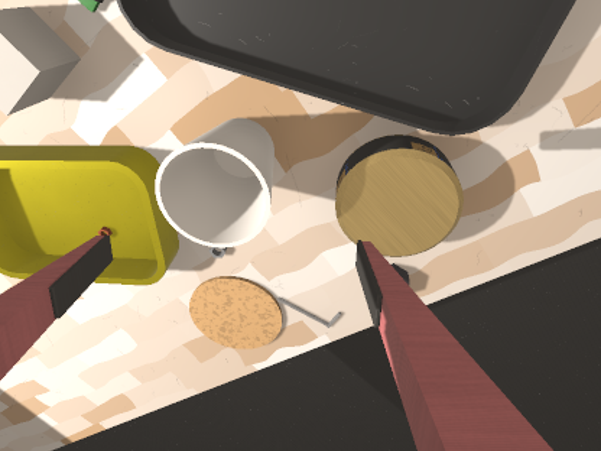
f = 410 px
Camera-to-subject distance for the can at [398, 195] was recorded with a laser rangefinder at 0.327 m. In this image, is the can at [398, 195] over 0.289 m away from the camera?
Yep
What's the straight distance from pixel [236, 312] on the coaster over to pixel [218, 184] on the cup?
0.176 m
